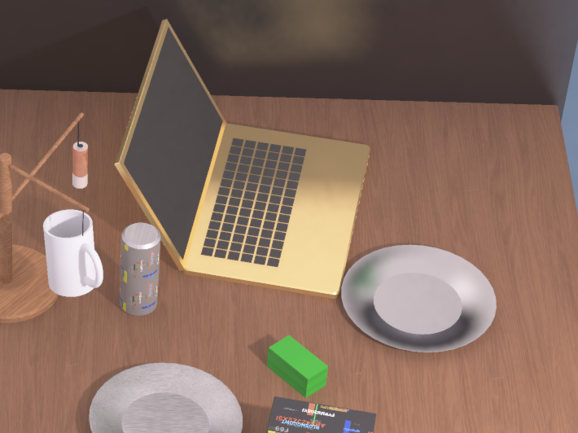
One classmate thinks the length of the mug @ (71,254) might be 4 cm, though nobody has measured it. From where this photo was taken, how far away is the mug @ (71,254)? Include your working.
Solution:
Real span ~ 11.5 cm
Edges: (69, 210), (77, 295)
Span in the image = sqrt((77 - 69)**2 + (295 - 210)**2) = 85 px
Focal length ~ 2330 px
Depth = focal length * real span / span in the image = 2330 * 11.5 / 85 = 315.2 cm
